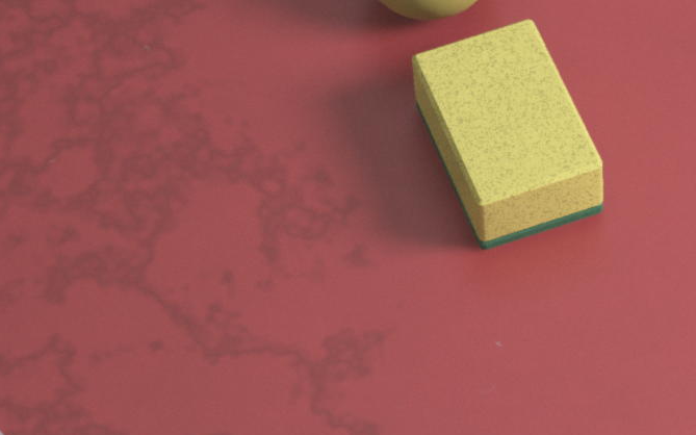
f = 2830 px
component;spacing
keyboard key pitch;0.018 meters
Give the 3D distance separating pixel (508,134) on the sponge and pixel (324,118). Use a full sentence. In the real scene, pixel (508,134) on the sponge and pixel (324,118) are separated by 0.1 meters, point to point.
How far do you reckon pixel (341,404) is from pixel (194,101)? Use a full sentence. The distance from pixel (341,404) to pixel (194,101) is 0.19 meters.
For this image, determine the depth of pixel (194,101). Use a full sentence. The camera is separated from pixel (194,101) by 1.35 meters.
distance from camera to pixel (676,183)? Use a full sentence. The camera sees pixel (676,183) at a depth of 1.3 meters.
